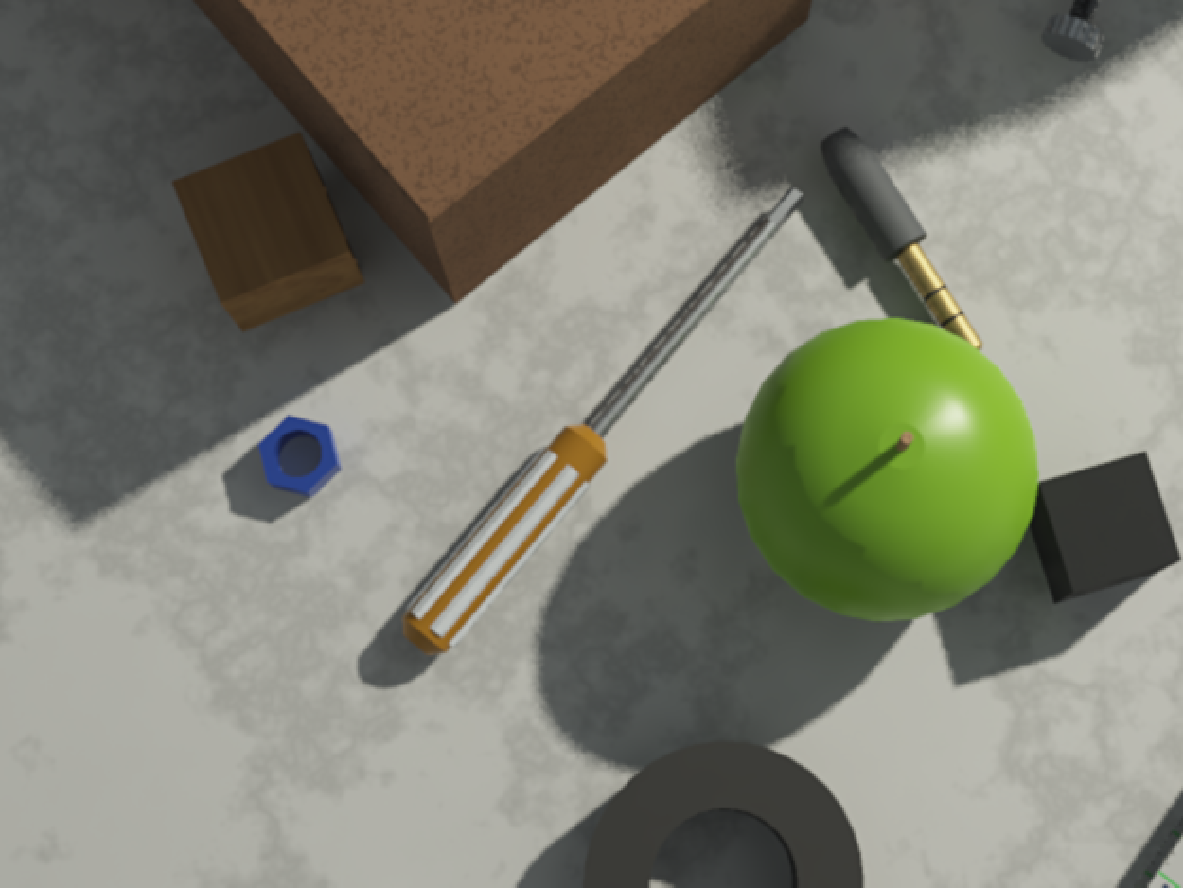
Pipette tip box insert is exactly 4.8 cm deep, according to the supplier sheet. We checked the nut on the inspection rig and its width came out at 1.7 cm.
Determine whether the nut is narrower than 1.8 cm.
yes
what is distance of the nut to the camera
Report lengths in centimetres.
around 50.8 cm
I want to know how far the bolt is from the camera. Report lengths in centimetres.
around 53.9 cm
